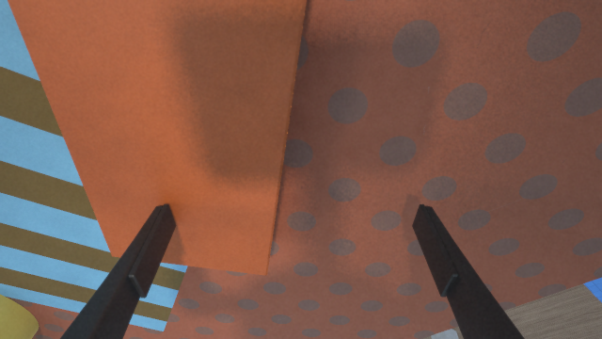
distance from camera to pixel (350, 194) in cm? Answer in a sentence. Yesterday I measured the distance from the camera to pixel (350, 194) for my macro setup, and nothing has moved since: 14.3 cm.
Pixel (350, 194) is at a depth of 14.3cm.
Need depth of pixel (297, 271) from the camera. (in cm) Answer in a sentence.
Measured from the camera, pixel (297, 271) is 18.5cm away.
